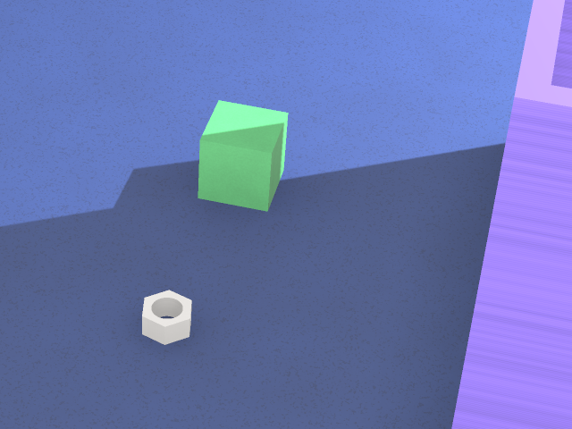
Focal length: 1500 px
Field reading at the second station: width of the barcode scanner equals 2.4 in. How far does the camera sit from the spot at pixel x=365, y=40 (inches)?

roughly 31.3 in

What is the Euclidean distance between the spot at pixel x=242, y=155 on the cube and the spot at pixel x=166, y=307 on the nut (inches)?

roughly 3.3 in

